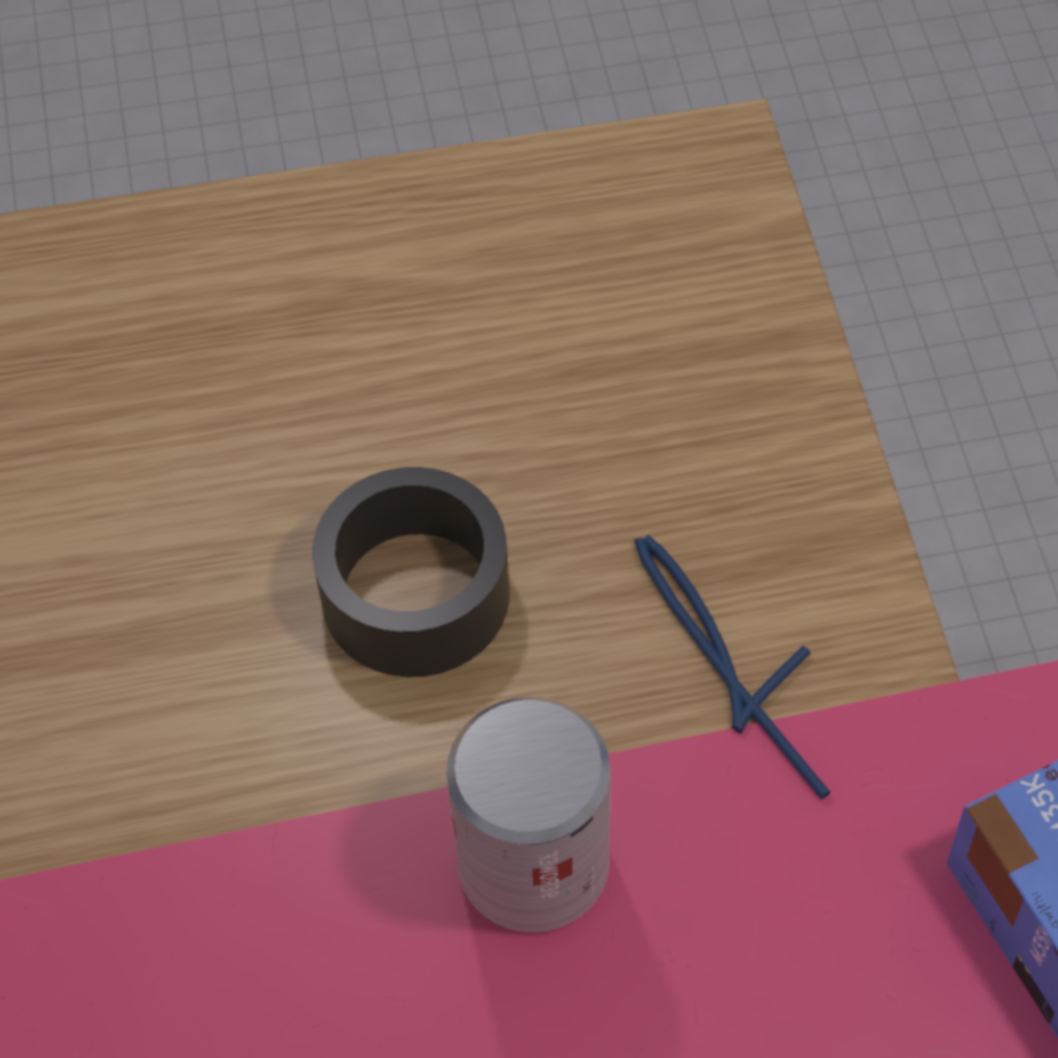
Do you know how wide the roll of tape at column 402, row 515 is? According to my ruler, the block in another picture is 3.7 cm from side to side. 9.6 cm
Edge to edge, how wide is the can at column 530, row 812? 7.1 cm
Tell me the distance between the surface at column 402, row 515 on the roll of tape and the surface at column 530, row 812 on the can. 24.5 cm
